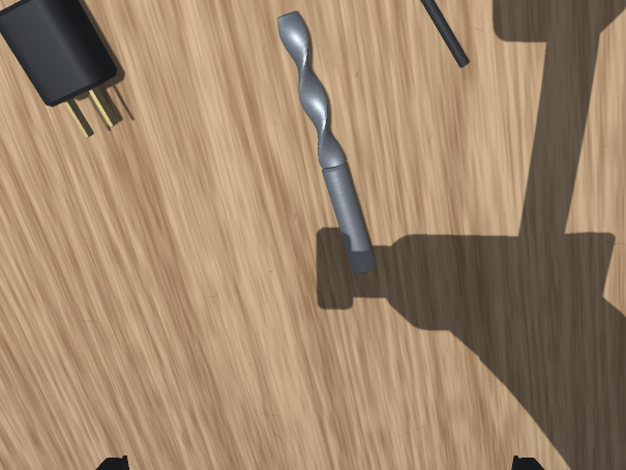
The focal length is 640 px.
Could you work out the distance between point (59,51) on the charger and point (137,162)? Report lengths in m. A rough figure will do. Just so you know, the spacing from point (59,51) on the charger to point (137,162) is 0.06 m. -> The 3D distance between point (59,51) on the charger and point (137,162) comes to 0.06 m.
